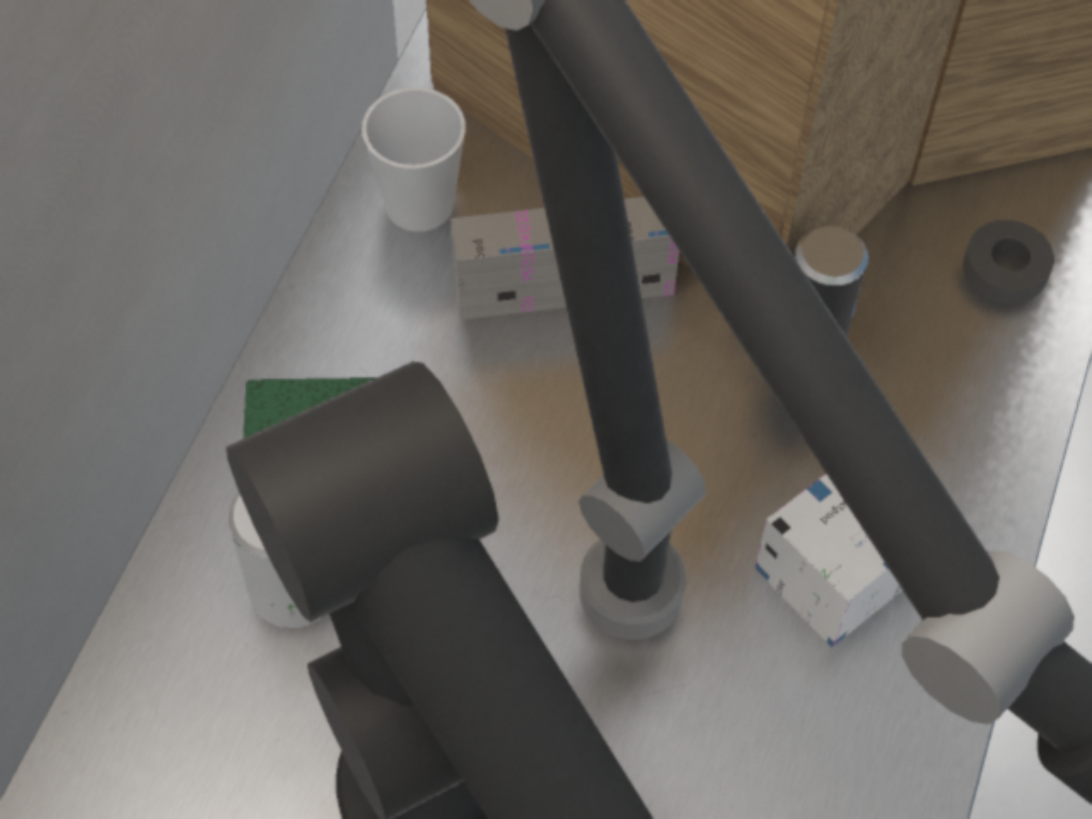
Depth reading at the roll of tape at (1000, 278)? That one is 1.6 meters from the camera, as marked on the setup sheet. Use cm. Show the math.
Depth ≈ 160.0 cm (from the question)
Answer: 160.0 cm
